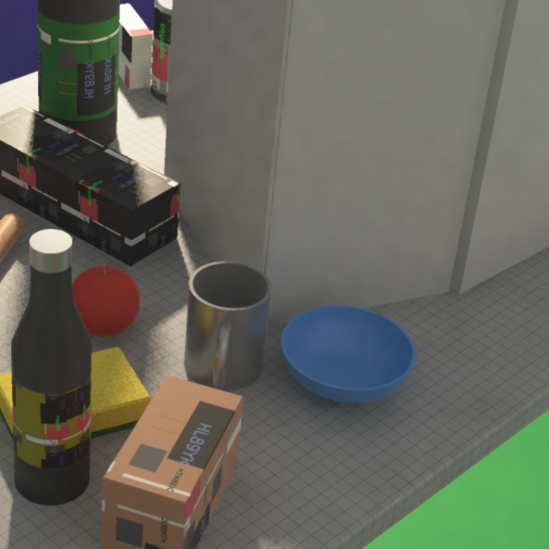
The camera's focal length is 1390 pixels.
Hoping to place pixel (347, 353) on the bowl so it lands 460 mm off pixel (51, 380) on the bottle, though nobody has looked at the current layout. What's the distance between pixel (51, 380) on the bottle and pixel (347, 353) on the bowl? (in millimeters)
344
